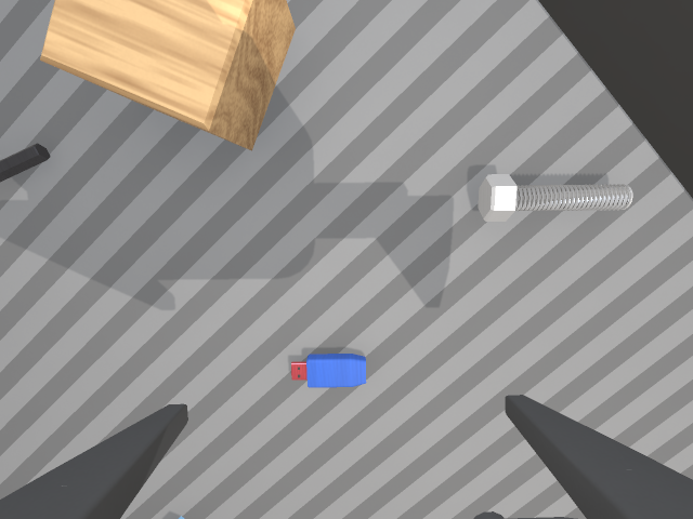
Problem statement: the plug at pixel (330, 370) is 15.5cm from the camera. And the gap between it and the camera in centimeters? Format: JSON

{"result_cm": 15.5}

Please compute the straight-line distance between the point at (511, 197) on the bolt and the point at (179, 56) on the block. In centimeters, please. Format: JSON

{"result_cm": 11.4}

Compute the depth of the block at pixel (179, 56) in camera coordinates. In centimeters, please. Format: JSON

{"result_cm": 9.7}

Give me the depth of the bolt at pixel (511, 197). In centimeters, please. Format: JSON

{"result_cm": 13.4}

